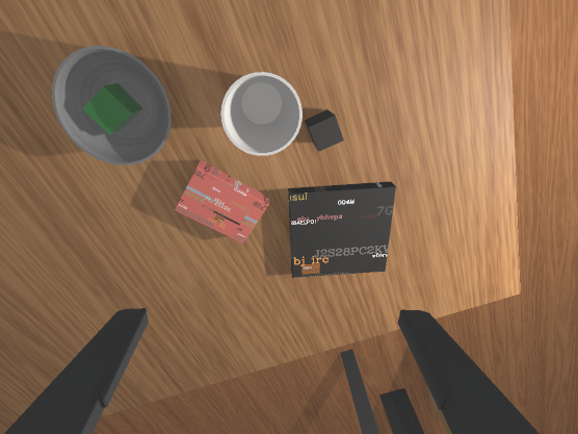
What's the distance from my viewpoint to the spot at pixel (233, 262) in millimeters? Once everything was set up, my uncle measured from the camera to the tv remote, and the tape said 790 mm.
~502 millimetres

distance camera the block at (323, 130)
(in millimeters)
~367 millimetres

